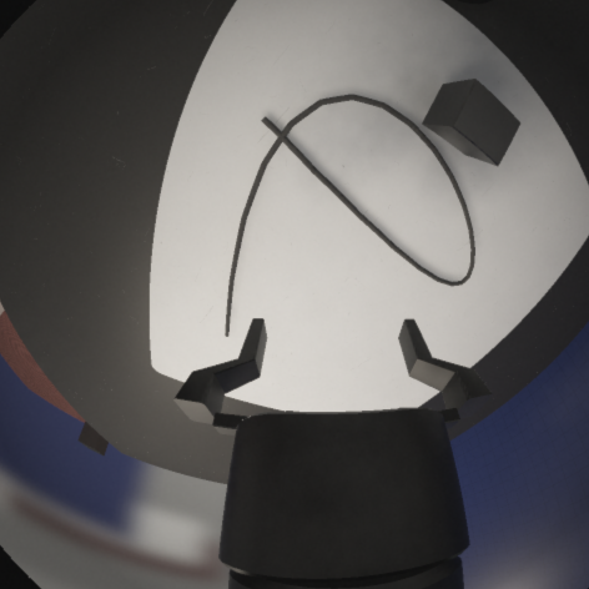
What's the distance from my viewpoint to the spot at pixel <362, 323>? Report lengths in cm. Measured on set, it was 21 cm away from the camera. 21 cm
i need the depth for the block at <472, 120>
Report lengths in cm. 8 cm
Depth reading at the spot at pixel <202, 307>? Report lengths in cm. 21 cm
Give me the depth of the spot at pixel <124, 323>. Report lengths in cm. 23 cm
